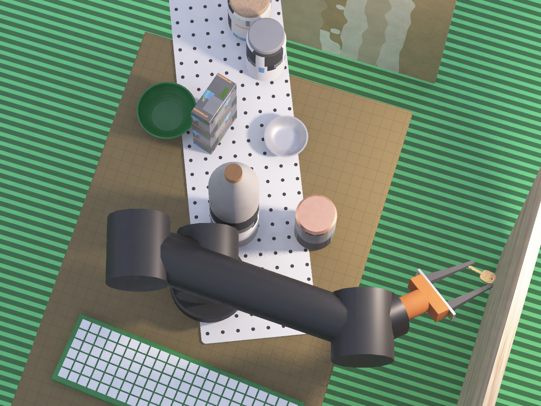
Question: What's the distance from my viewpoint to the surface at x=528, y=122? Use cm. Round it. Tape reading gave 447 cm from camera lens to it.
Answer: It's 447 cm away.

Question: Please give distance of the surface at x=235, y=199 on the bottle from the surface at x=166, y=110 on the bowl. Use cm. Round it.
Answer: I get 38 cm.

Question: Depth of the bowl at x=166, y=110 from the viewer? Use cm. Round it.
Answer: Depth: 366 cm.

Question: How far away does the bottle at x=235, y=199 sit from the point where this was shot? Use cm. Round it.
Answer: Depth: 335 cm.

